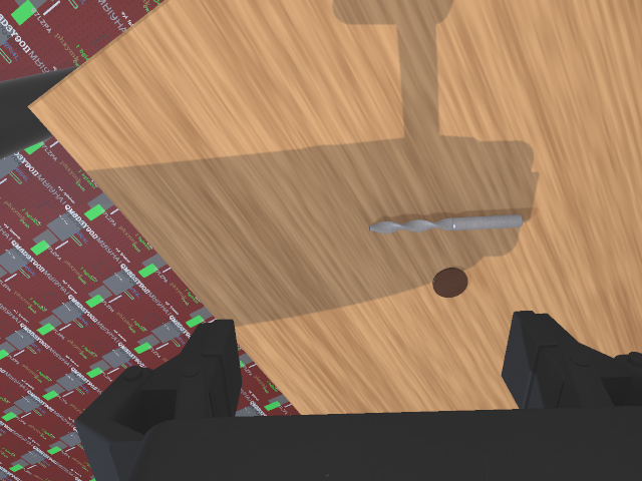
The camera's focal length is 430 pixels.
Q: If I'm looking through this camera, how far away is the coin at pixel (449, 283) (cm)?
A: 31 centimetres
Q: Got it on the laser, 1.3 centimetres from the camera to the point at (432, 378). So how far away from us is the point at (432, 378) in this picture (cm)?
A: It looks closer to 35 centimetres, so I'd double-check that 1.3 centimetres.
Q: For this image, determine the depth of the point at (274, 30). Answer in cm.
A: 23 centimetres
